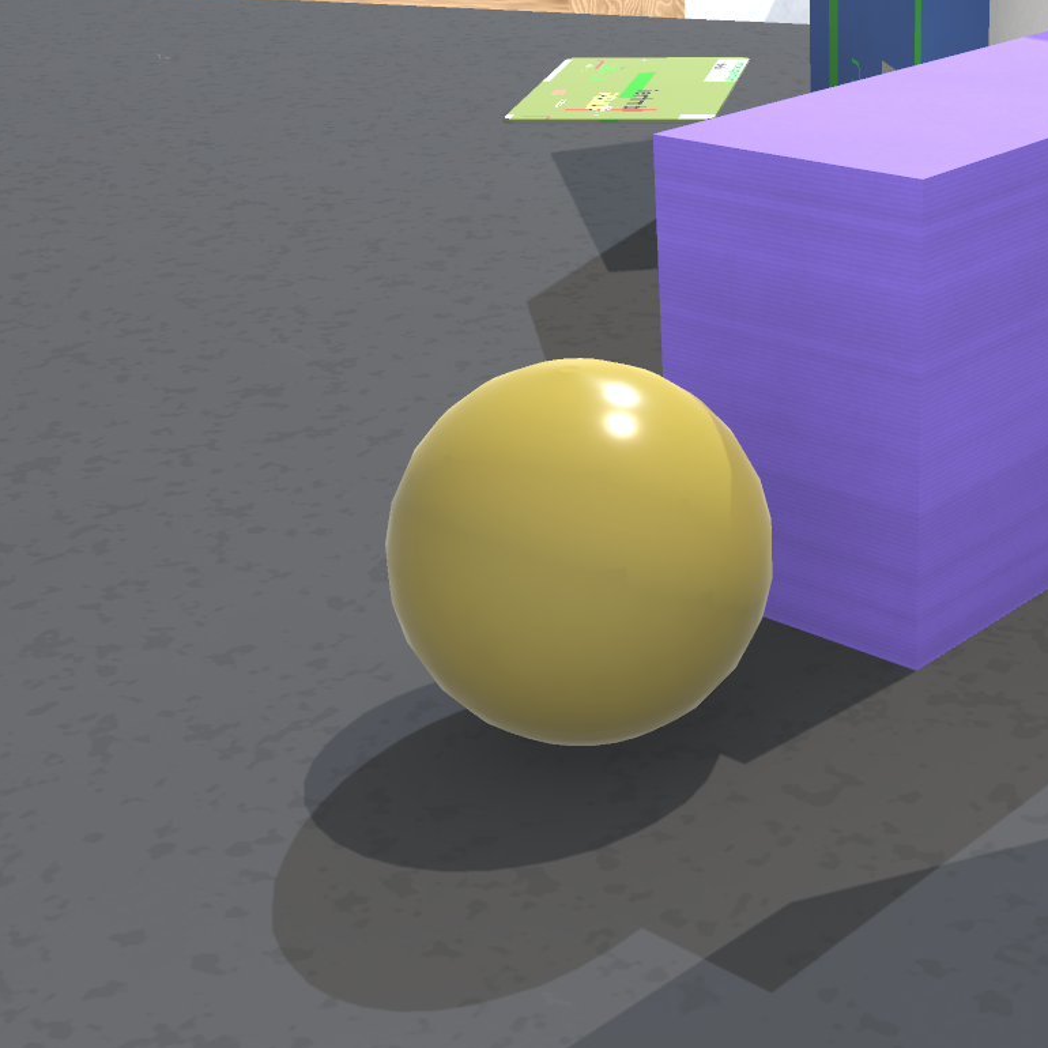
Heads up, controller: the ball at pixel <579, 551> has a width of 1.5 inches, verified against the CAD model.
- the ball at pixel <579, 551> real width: 1.5 inches.
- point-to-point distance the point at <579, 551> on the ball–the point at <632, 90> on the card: 14.4 inches.
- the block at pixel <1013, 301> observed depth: 8.6 inches.
